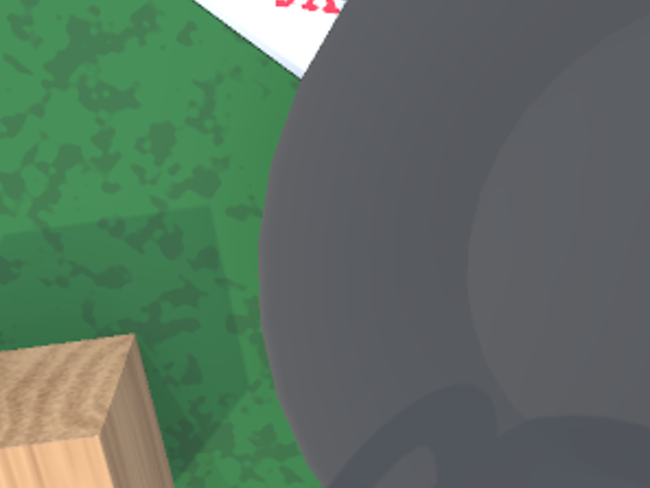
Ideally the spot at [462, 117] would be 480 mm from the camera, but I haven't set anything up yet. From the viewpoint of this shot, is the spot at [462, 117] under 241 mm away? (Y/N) N.
